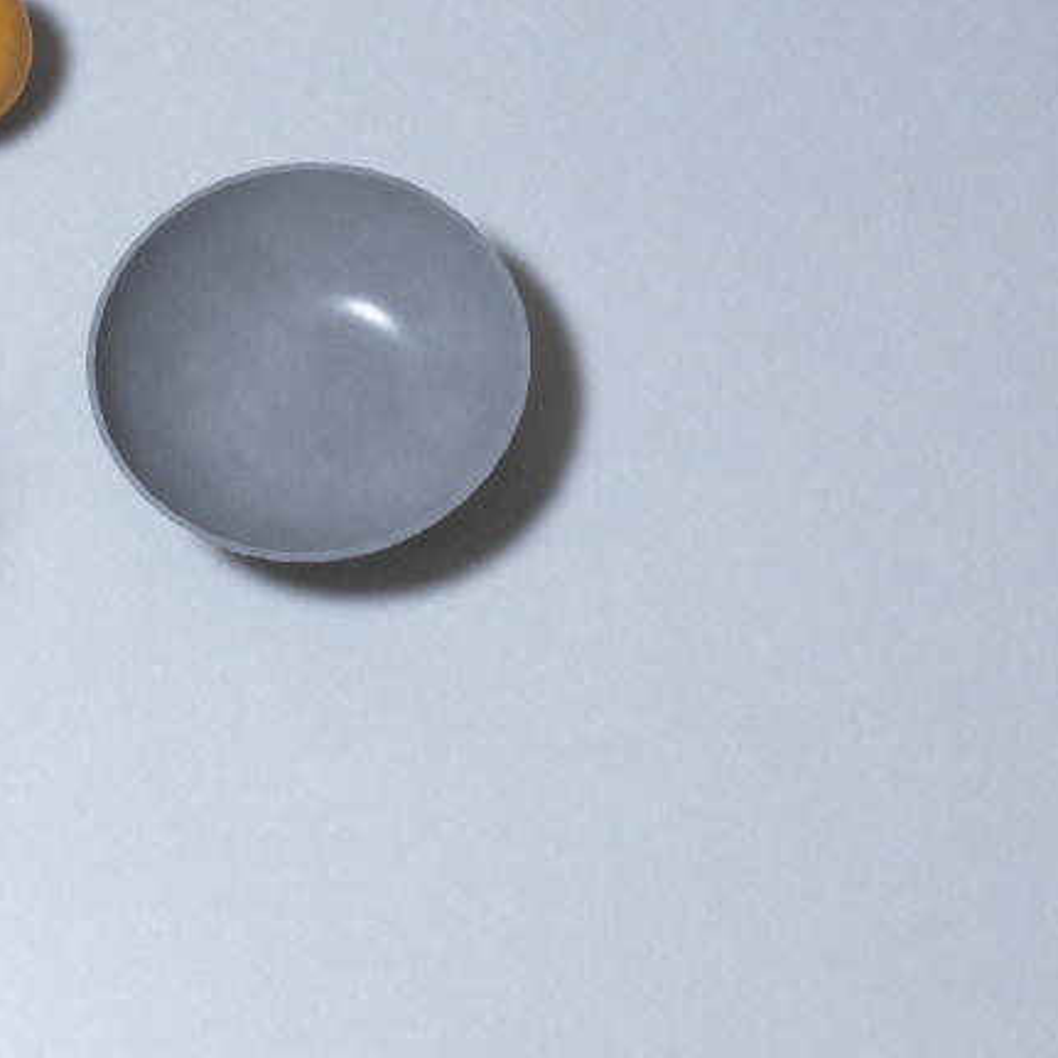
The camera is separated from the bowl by 116 cm.
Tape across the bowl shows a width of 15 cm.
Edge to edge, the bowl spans 15 cm.
